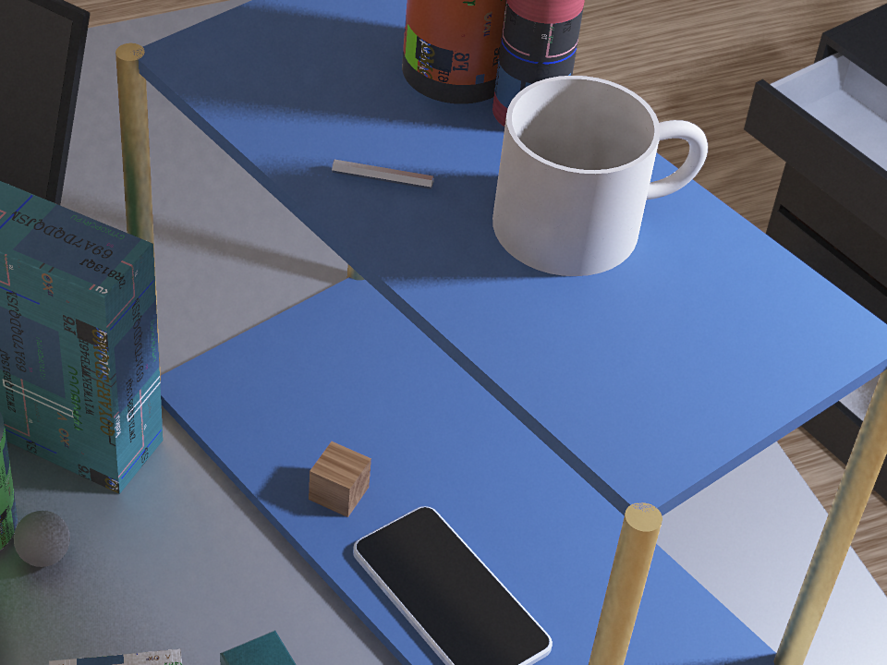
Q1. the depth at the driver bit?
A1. Estimated at 1.078 meters.

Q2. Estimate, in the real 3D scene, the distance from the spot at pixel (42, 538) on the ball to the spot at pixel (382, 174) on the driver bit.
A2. ~0.372 meters

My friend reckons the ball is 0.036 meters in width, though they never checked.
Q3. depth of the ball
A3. The depth is 1.254 meters.

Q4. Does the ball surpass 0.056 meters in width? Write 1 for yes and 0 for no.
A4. 0

